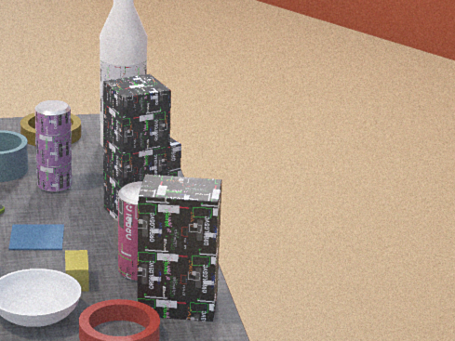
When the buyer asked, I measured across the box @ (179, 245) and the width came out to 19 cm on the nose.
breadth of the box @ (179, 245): 19 cm
